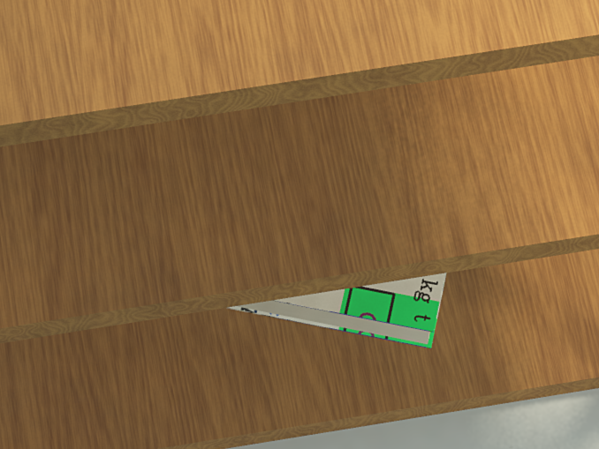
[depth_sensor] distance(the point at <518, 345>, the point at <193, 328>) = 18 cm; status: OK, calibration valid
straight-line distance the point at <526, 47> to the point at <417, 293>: 36.5 cm
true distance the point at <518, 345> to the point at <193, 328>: 18 cm
